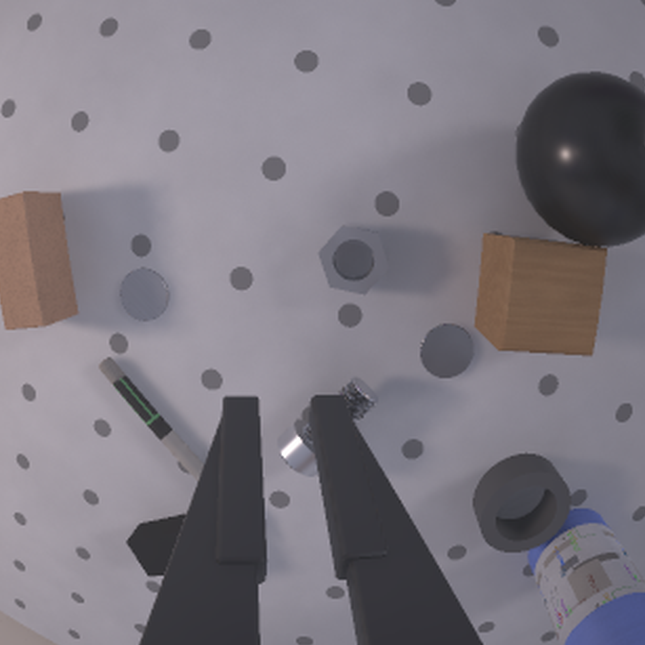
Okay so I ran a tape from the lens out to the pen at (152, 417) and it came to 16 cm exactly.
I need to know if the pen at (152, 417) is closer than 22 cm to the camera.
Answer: yes
